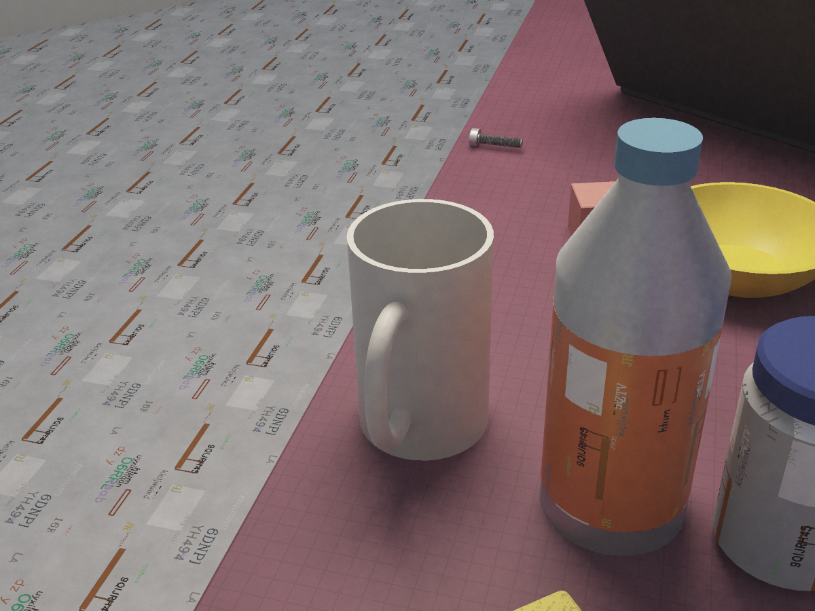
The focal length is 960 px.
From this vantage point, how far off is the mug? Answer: About 430 mm
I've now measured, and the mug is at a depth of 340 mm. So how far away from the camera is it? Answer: 340 mm
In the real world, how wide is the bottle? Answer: About 51 mm
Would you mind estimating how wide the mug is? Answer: About 51 mm
